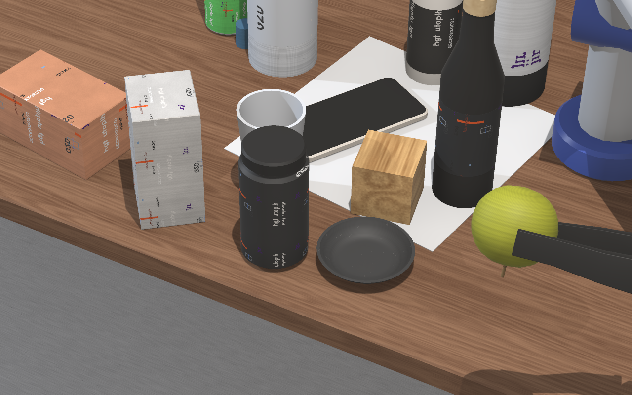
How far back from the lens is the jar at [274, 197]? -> 136 cm
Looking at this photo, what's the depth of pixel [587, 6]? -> 143 cm
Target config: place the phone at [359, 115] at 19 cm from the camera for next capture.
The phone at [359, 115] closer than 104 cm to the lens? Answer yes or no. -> no
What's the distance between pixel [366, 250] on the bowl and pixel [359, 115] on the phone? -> 20 cm
